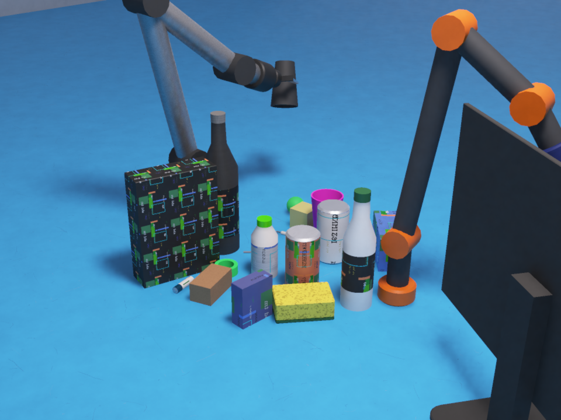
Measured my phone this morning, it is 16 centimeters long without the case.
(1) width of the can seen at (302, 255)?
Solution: Width-wise, the can seen at (302, 255) comes in at 6 centimeters.
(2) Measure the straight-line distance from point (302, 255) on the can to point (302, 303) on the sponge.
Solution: Taking depth into account, point (302, 255) on the can and point (302, 303) on the sponge are 10 centimeters apart.
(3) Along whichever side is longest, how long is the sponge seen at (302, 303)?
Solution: The overall length of the sponge seen at (302, 303) works out to 11 centimeters.
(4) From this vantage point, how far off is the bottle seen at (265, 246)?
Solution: The bottle seen at (265, 246) is at a depth of 141 centimeters.
